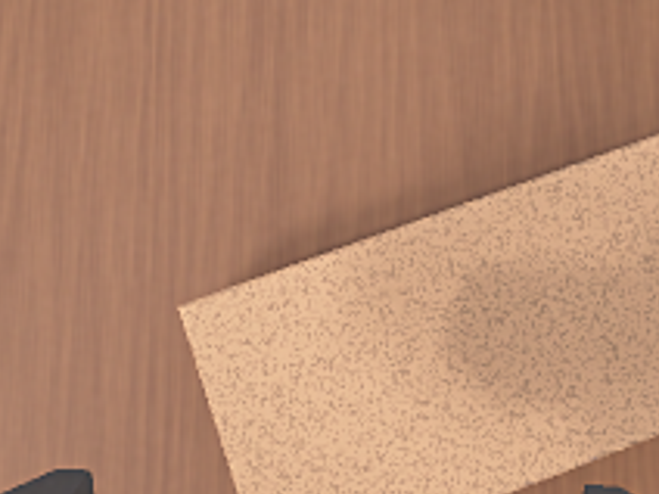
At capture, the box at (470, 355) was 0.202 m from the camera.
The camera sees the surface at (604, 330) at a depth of 0.201 m.
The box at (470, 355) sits 0.202 m from the camera.
